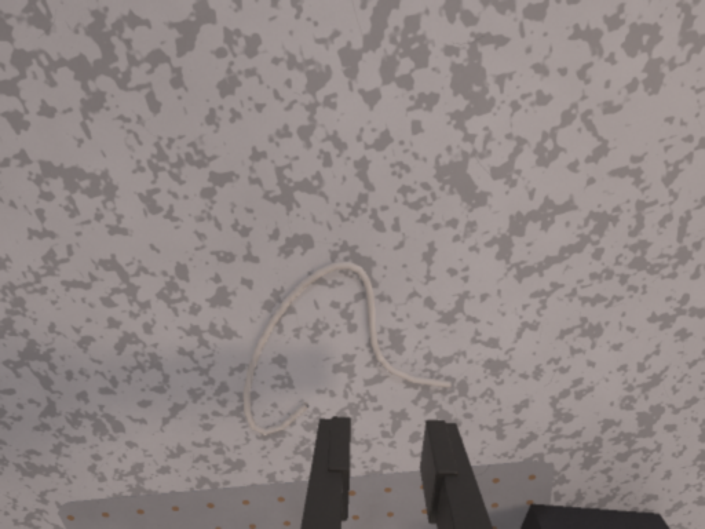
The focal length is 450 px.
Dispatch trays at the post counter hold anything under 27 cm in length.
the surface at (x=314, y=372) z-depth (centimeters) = 20.7
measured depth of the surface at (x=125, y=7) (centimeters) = 14.6
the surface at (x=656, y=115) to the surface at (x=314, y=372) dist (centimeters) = 17
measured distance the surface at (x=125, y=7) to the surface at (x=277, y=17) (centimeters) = 4.9
